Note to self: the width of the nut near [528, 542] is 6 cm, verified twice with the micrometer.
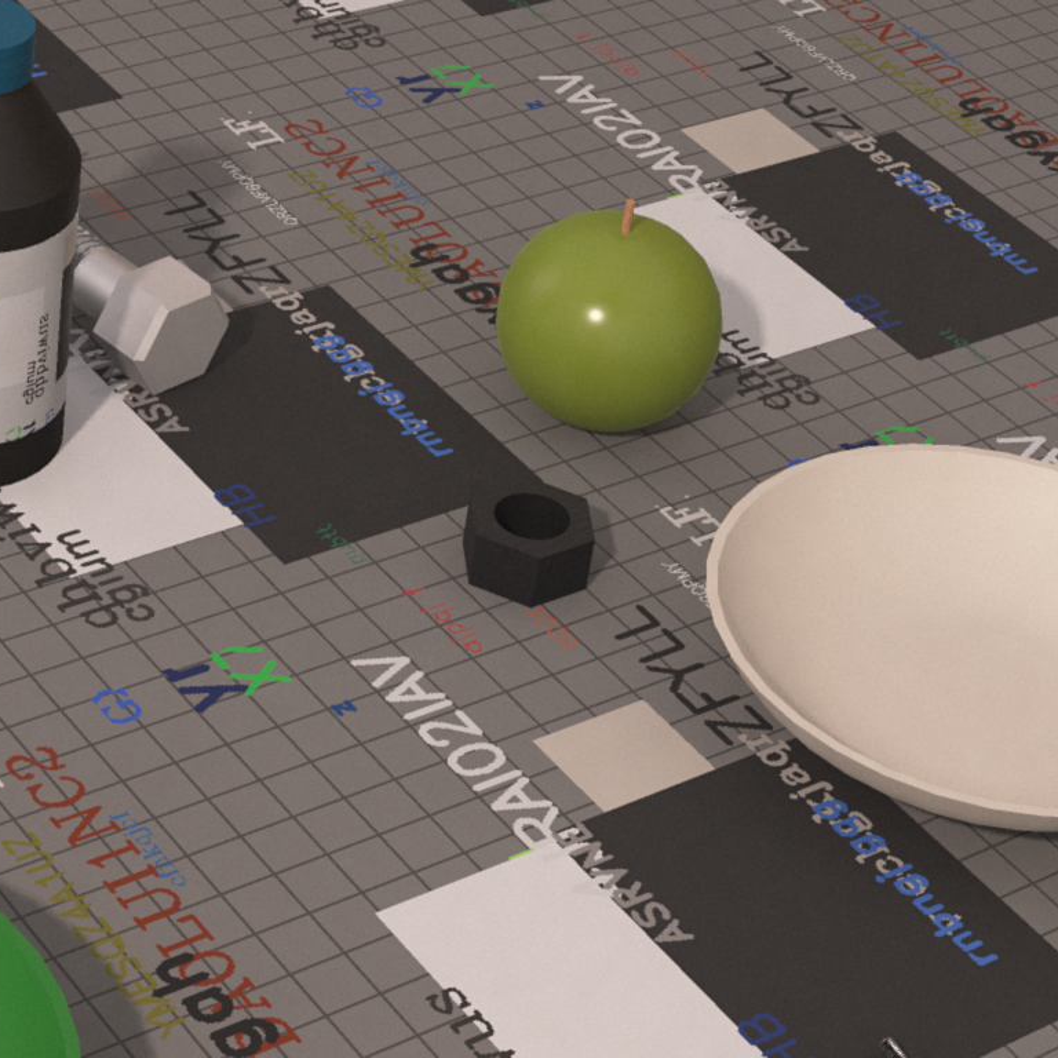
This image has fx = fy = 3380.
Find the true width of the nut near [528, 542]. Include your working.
Physical size ≈ 6.0 cm, as given
There's nothing to calculate: the width is 6.0 cm.
